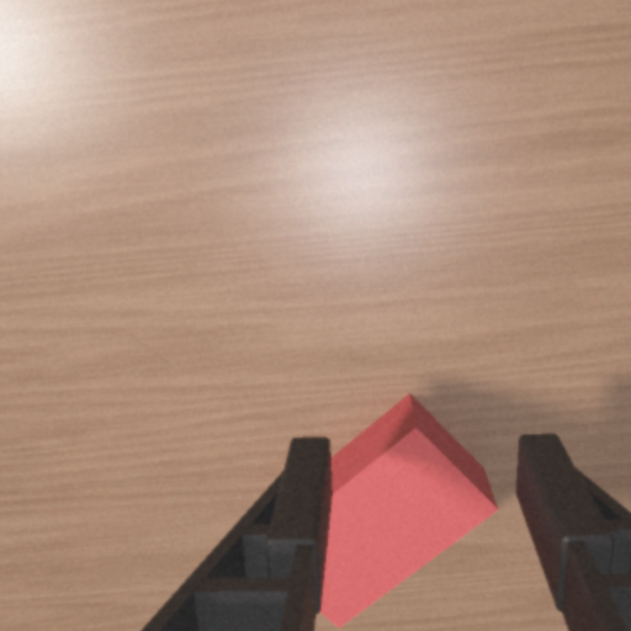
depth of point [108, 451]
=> Approx. 20.1 centimeters.
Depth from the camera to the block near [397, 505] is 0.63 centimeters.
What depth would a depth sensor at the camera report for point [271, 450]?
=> Approx. 19.7 centimeters.
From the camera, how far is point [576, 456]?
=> Approx. 19.1 centimeters.
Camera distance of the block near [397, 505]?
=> 0.63 centimeters can't be right. It looks like about 17.7 centimeters.
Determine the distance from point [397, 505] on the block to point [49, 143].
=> Approx. 13.7 centimeters.
